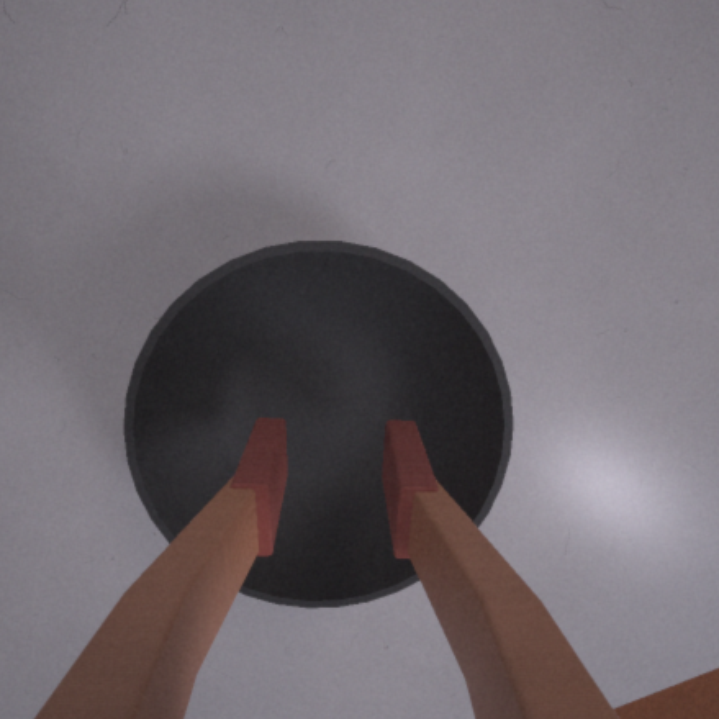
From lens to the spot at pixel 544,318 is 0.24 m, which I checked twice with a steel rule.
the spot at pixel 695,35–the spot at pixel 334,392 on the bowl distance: 0.25 m.
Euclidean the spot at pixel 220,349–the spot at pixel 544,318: 0.18 m.
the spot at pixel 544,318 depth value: 0.24 m.
